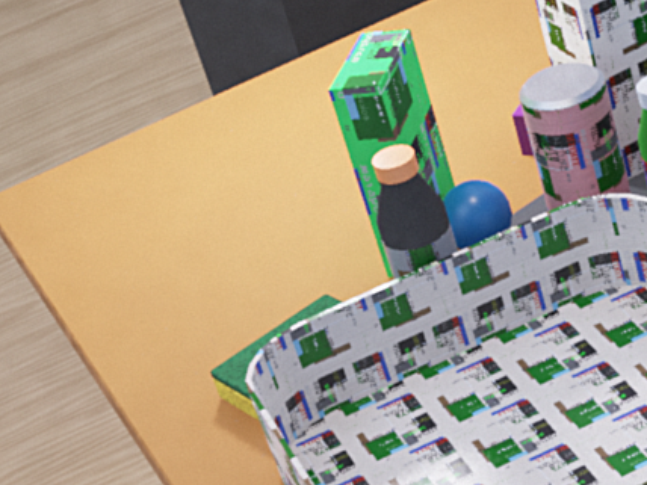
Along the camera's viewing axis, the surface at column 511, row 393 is 1.37 metres out.
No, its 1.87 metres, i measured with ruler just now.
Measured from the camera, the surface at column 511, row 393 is 1.87 metres away.
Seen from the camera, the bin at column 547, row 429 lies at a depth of 1.81 metres.
